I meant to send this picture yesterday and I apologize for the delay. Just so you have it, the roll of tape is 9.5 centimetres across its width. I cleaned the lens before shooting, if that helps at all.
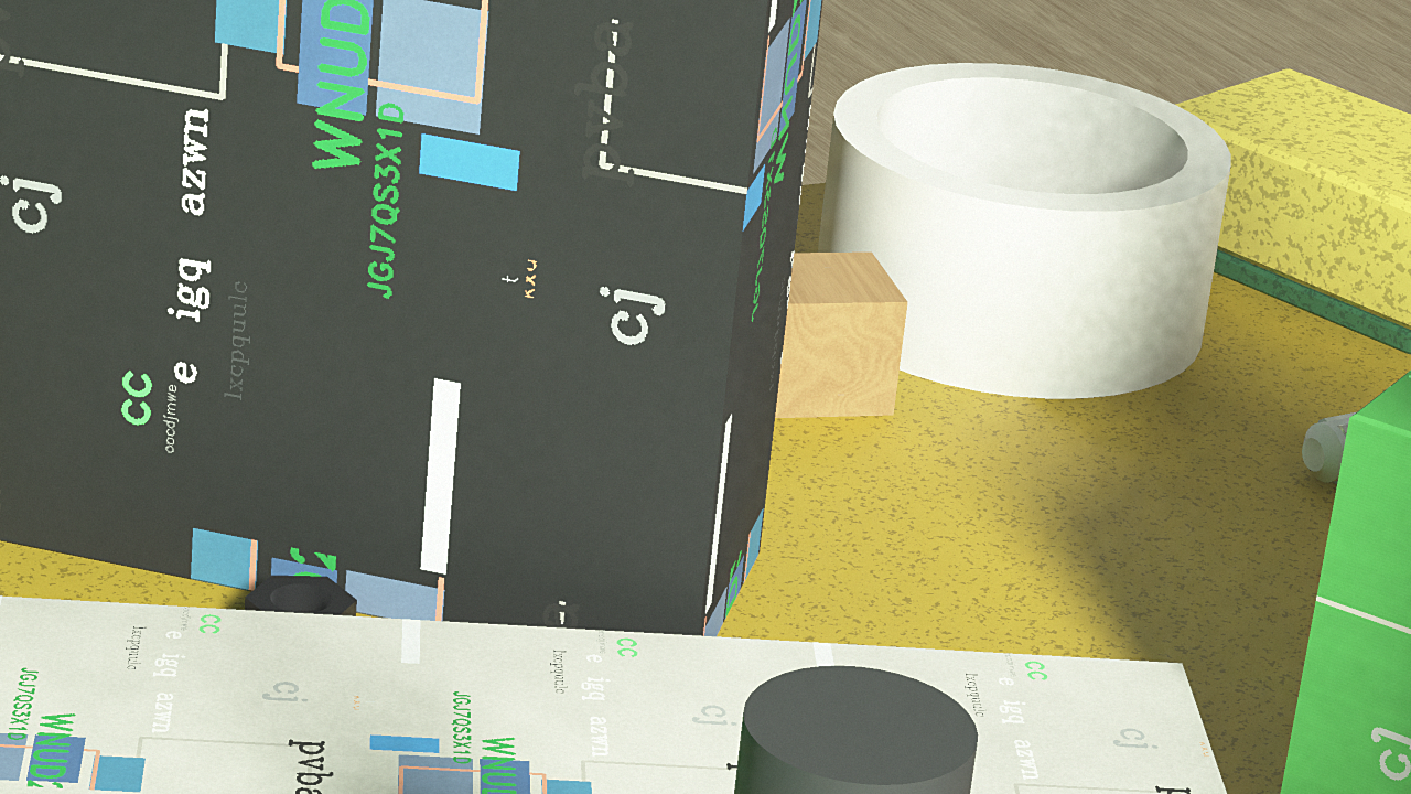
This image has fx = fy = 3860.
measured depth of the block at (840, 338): 88.7 centimetres
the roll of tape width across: 9.5 centimetres
